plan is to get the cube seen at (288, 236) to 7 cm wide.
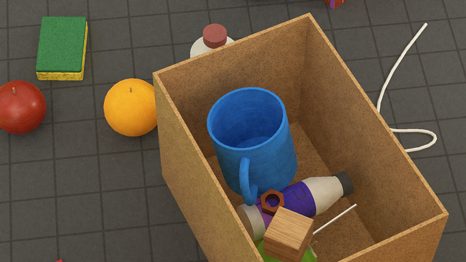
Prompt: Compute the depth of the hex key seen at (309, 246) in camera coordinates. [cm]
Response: The z-distance from the camera to the hex key seen at (309, 246) is 118.4 cm.

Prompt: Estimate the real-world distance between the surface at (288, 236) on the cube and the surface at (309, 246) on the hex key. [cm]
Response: Measured point to point, the surface at (288, 236) on the cube and the surface at (309, 246) on the hex key are 5.9 cm apart.

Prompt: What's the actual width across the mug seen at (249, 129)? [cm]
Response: The physical width of the mug seen at (249, 129) comes out to 8.7 cm.

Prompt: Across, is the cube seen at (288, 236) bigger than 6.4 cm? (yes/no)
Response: no

